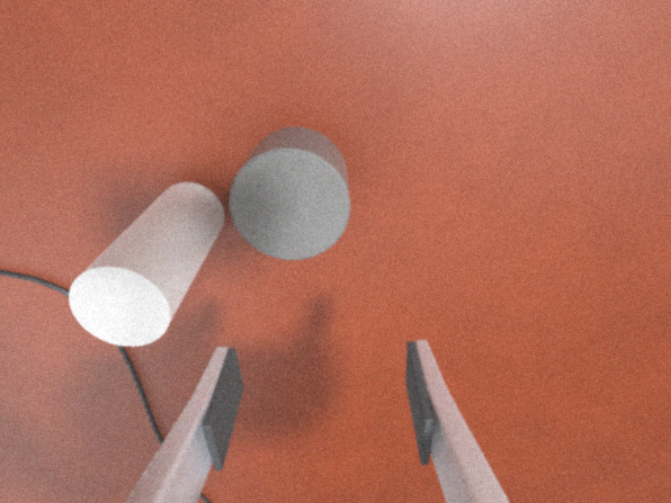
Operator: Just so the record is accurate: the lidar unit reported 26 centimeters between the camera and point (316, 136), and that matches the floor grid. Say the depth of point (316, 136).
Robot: 26 centimeters, as you mentioned.
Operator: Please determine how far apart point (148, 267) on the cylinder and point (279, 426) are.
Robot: Straight line: 26.9 centimeters.
